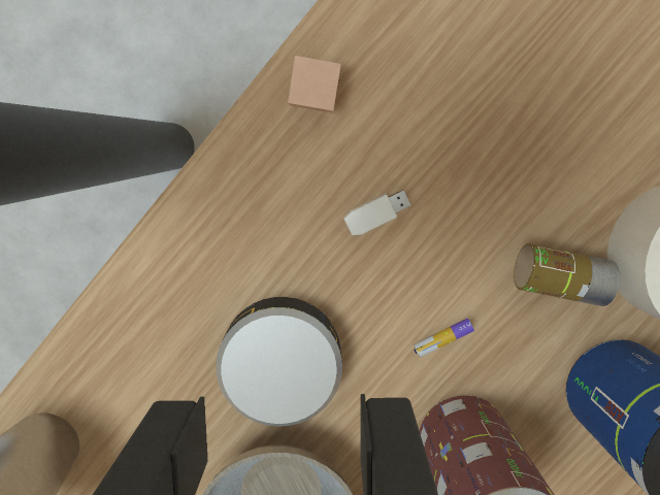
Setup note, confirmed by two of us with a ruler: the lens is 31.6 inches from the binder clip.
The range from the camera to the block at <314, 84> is 13.7 inches.
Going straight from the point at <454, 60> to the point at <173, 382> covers 11.8 inches.
